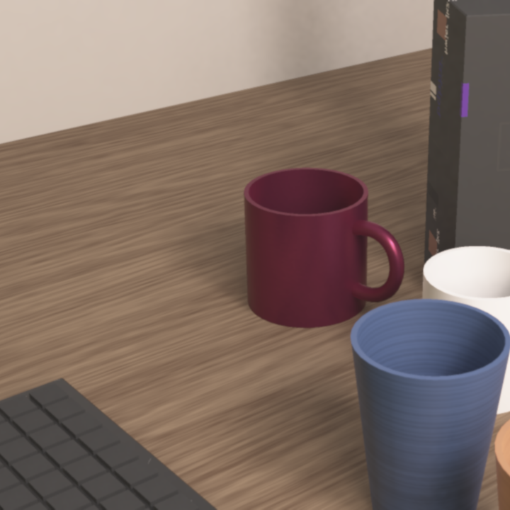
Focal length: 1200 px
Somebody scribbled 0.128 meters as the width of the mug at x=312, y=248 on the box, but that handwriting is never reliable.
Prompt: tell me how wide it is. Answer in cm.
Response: 10.3 centimeters

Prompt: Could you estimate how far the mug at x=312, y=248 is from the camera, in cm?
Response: 76.6 centimeters

